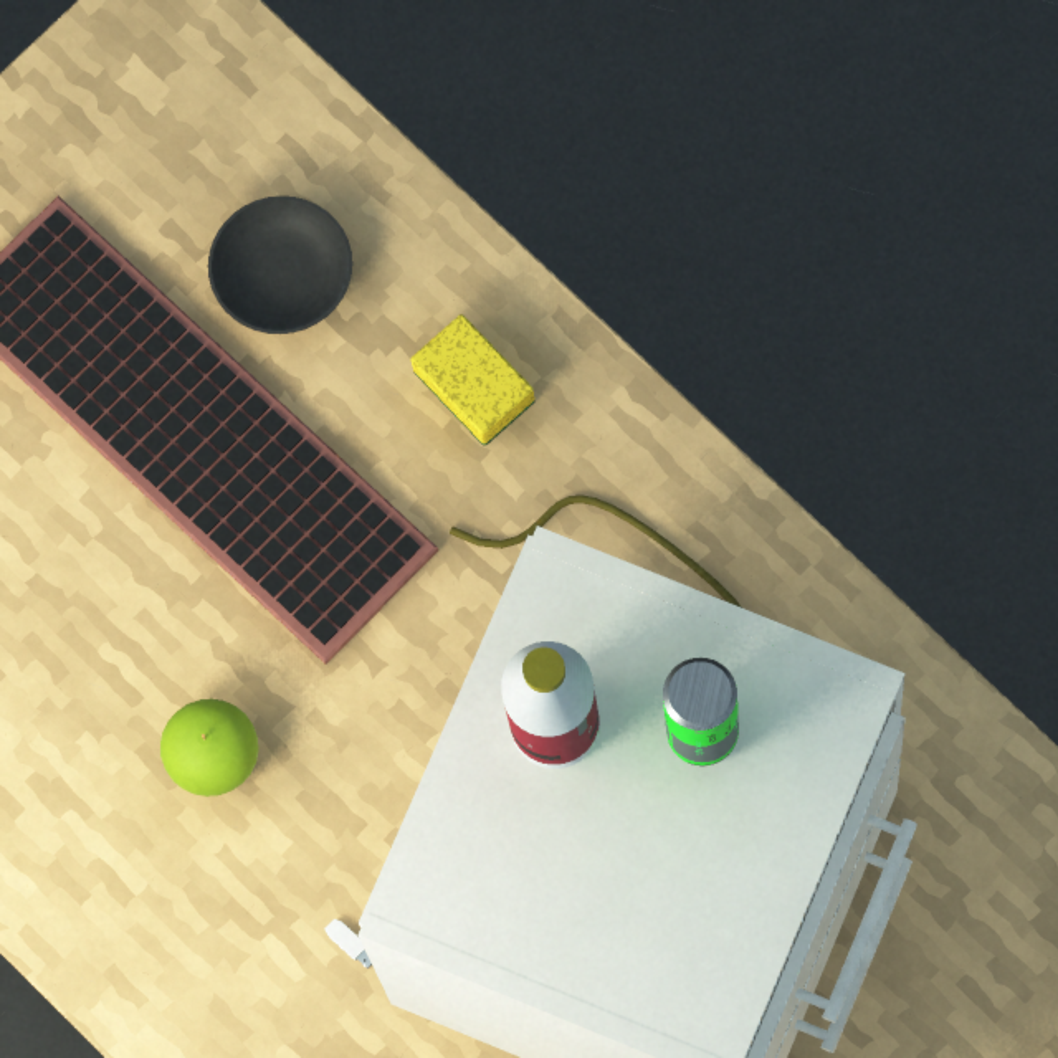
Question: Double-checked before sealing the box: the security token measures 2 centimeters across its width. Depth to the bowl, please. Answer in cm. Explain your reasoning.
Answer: Real span ≈ 11.6 cm
Endpoints: (209, 264), (351, 264)
Apparent span = 351 - 209 = 142 px
Focal length ≈ 5080 px
Distance = focal length · real span / apparent span = 5080 · 11.6 / 142 = 415.0 cm
